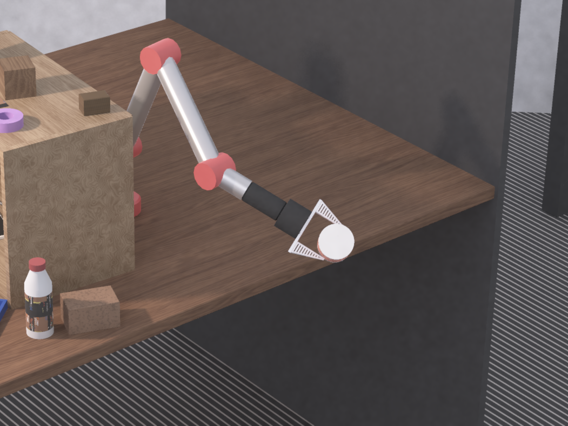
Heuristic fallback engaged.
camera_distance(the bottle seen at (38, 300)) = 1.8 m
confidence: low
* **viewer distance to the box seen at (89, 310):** 3.51 m.
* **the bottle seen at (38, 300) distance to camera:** 3.46 m.
